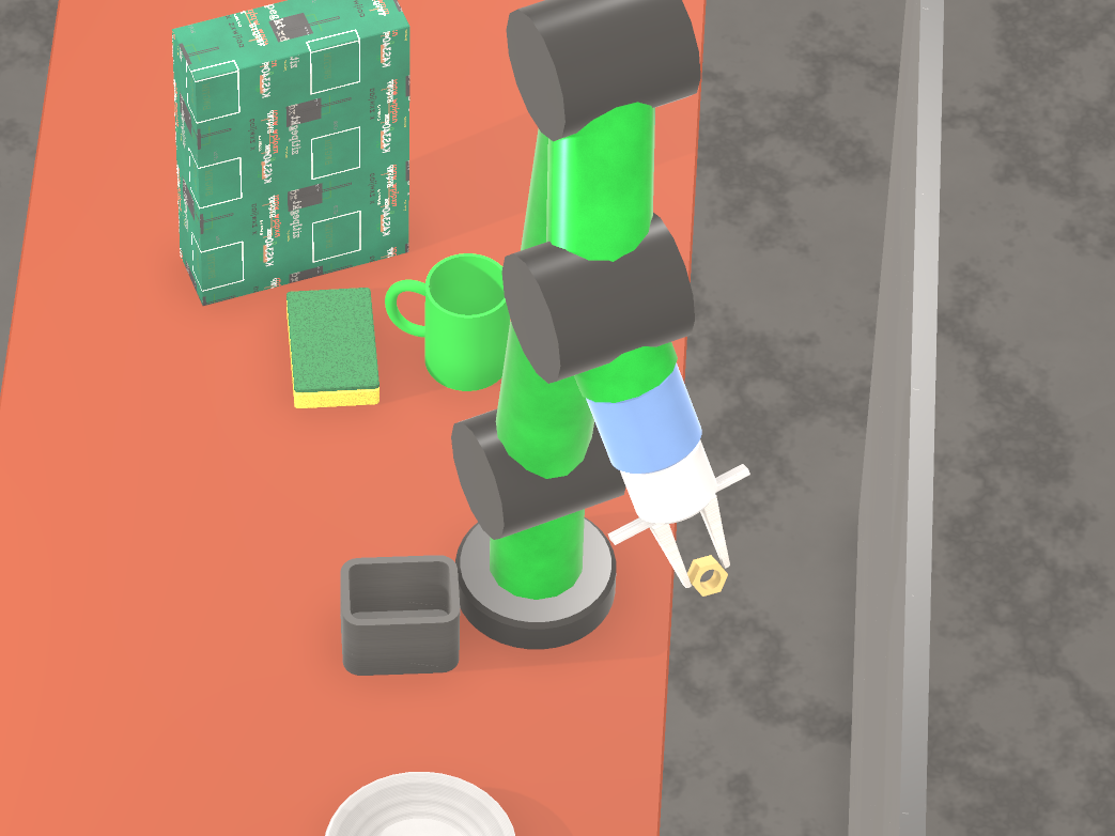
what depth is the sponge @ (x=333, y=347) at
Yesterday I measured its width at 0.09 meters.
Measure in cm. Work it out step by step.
True span = 9.0 cm (your figure)
Edges: (290, 351), (375, 344)
Span in the image = sqrt((375 - 290)**2 + (351 - 344)**2) = 85 px
Focal length ~ 6320 px
Depth = focal length * true span / span in the image = 6320 * 9.0 / 85 = 669.2 cm
